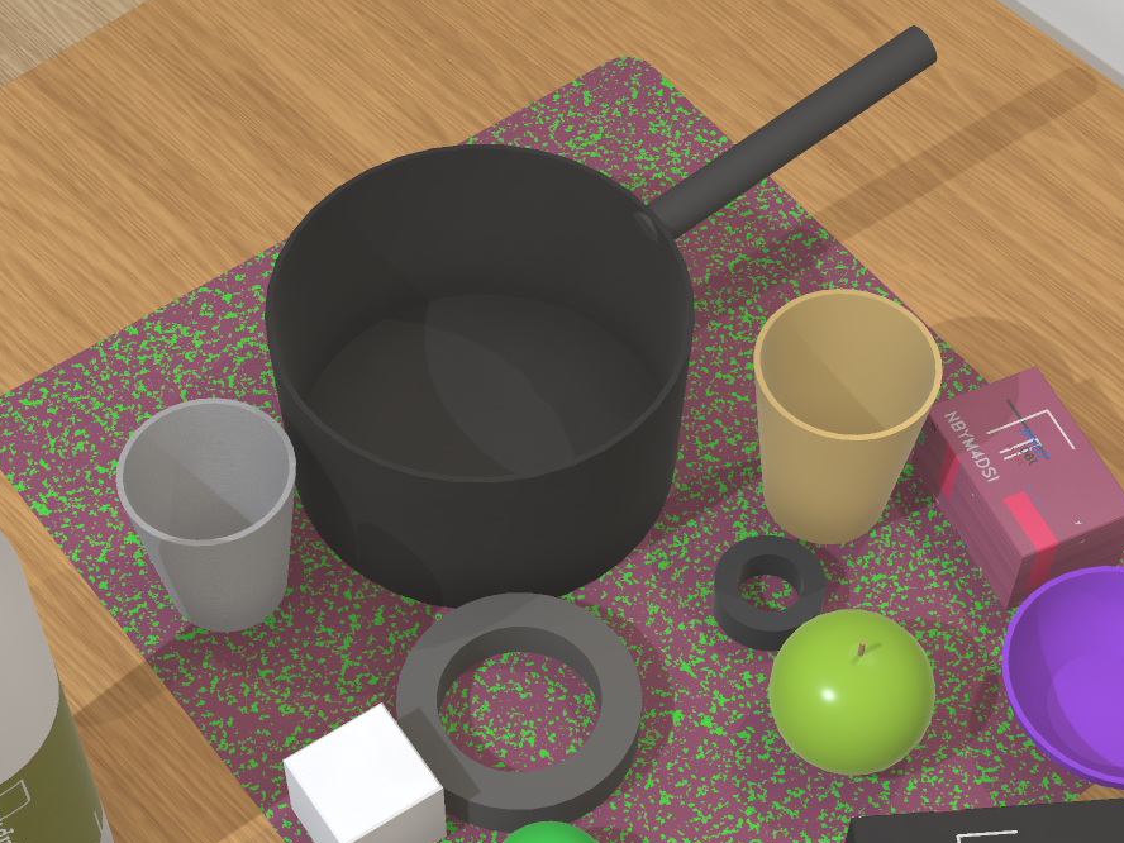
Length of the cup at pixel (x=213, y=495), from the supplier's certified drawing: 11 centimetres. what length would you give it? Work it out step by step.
Real size = 11.0 cm (from the question)
So the length is 11.0 cm.
